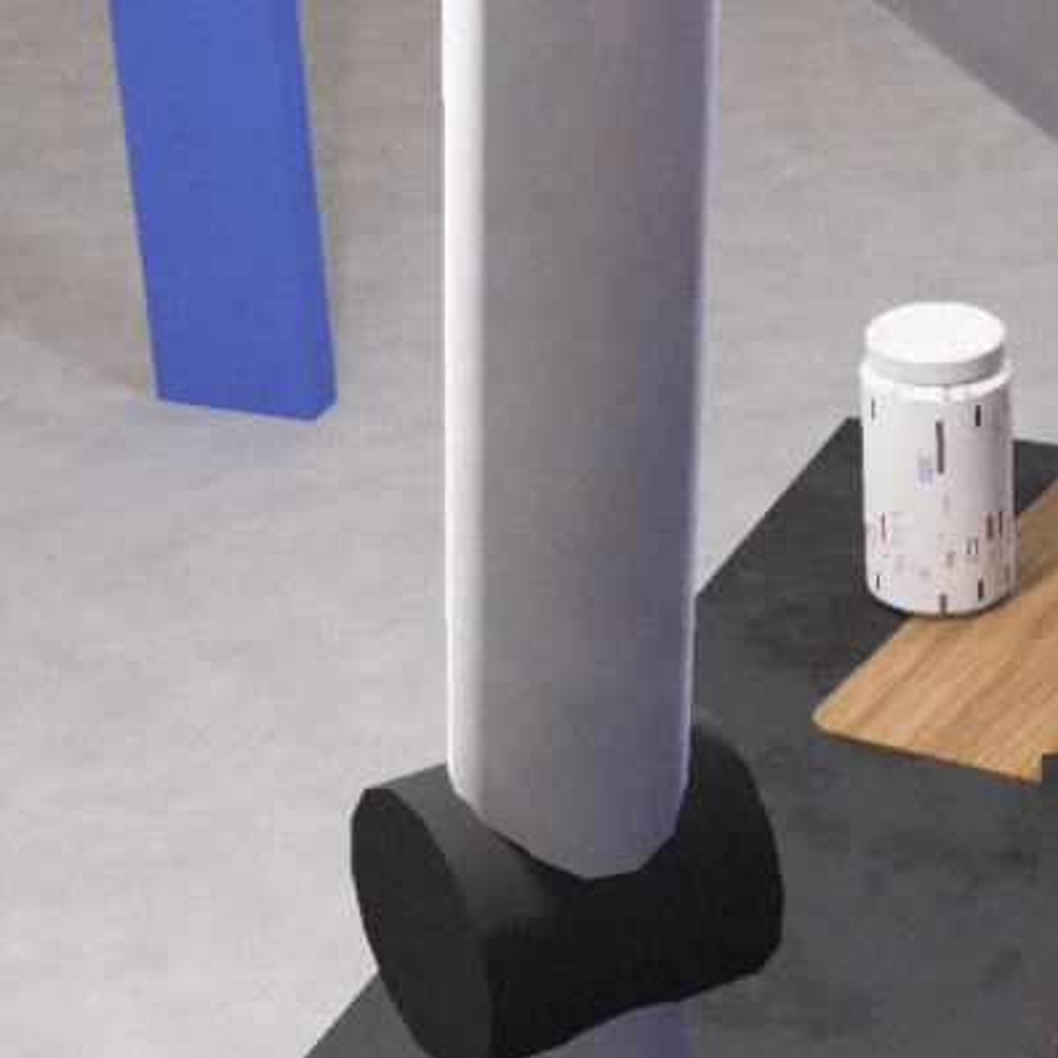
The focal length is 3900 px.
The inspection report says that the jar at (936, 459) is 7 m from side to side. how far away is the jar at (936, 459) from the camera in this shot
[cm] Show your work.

7 m can't be right, so I'll go by the picture.
True span ≈ 6.9 cm
Endpoints: (864, 461), (1011, 461)
Span in the image = 1011 − 864 = 147 px
Distance = focal length × true span ÷ span in the image = 3900 × 6.9 ÷ 147 = 183.1 cm
